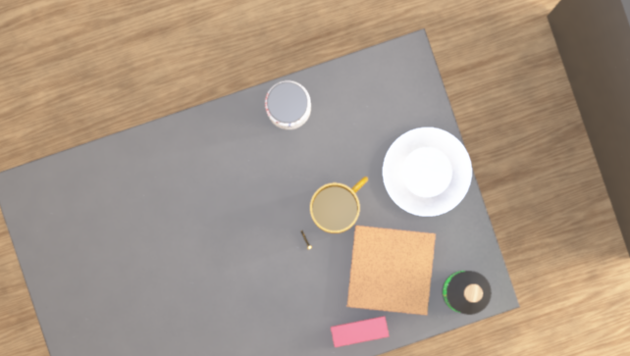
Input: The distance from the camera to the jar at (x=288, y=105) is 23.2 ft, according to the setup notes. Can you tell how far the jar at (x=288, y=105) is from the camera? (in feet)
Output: 23.2 ft.
